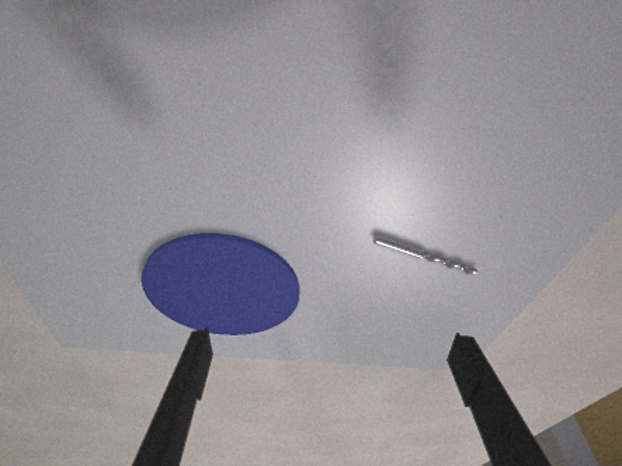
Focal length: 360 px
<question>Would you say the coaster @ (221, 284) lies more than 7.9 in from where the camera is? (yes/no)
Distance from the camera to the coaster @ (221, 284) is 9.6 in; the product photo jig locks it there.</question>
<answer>Yes.</answer>
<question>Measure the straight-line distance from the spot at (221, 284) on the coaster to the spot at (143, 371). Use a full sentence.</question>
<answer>The straight-line distance between the spot at (221, 284) on the coaster and the spot at (143, 371) is 7 in.</answer>
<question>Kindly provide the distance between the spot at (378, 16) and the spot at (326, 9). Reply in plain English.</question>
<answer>Straight-line distance, the spot at (378, 16) to the spot at (326, 9): 0.8 in.</answer>
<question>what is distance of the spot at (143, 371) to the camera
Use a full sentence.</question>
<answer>The spot at (143, 371) has a depth from the camera of 13.6 in.</answer>
